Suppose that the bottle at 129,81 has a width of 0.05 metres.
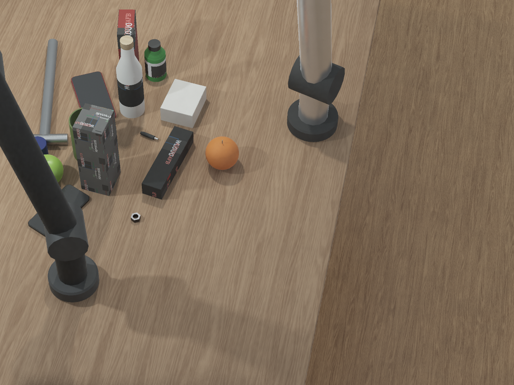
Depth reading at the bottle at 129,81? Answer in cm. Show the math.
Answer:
Physical size = 5.0 cm (your figure)
Edge pixels: (117, 77), (142, 75)
Size in pixels = sqrt((142 - 117)^2 + (77 - 75)^2) = 25 px
Focal length ≈ 1160 px
Depth = focal length * physical size / size in pixels = 1160 * 5.0 / 25 = 232.0 cm
